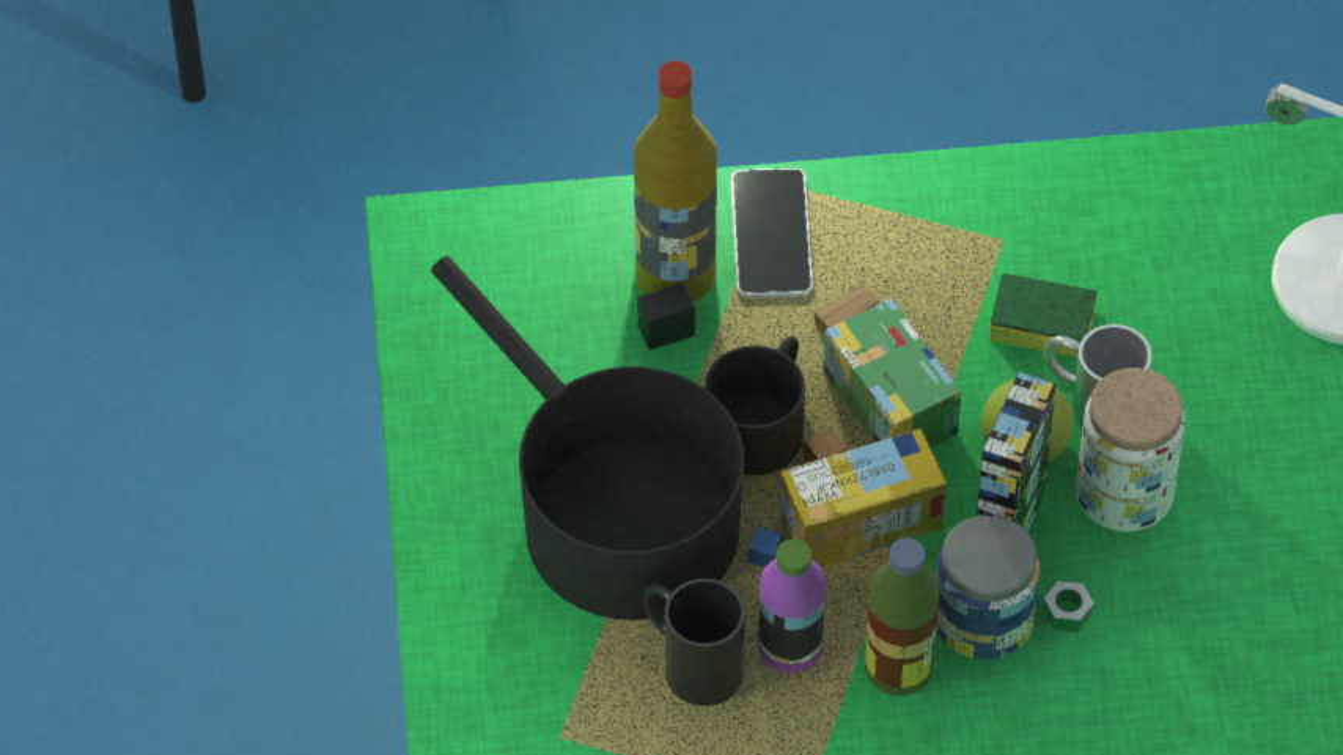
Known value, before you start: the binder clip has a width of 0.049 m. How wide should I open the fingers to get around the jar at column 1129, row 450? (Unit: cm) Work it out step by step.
Depth ≈ 415.6 cm
Edges: (1080, 442), (1178, 456)
Size in pixels = √((1178 − 1080)² + (456 − 442)²) = 99 px
Focal length ≈ 4690 px
Real size = depth × size in pixels ÷ focal length = 415.6 × 99 ÷ 4690 = 8.8 cm
